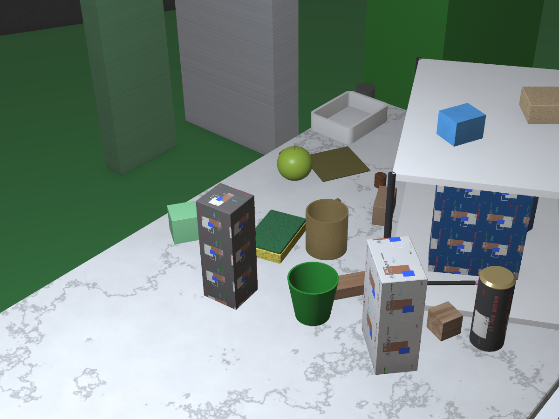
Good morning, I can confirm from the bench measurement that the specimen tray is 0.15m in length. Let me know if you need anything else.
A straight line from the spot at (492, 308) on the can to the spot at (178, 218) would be 0.58m long.
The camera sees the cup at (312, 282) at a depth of 1.34m.
